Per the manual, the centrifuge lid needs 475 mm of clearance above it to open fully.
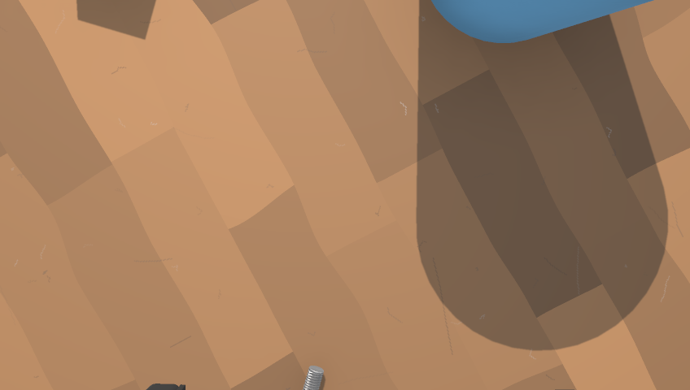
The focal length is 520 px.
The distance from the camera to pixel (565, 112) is 198 mm.
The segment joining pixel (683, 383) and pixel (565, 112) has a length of 116 mm.
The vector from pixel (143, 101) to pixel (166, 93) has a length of 9 mm.
